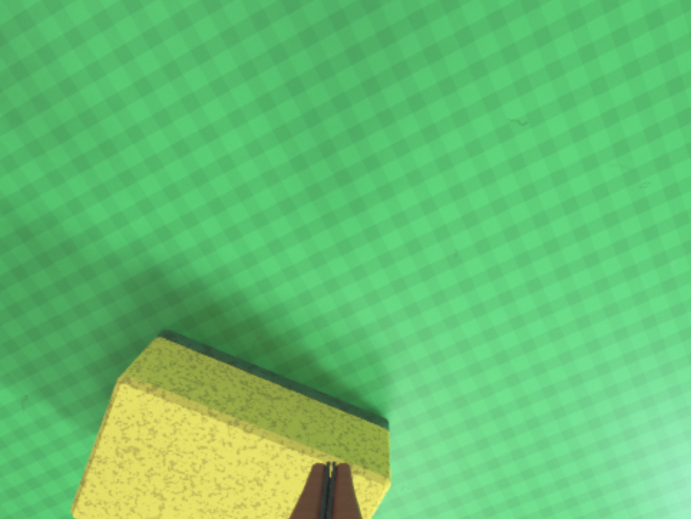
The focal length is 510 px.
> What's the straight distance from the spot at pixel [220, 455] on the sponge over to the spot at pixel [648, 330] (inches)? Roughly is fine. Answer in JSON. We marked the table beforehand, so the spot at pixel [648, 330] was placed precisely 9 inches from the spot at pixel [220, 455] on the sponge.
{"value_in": 9}
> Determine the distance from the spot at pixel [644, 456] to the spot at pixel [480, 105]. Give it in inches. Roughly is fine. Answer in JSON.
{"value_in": 9}
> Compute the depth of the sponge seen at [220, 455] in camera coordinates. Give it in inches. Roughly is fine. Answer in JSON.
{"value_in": 10}
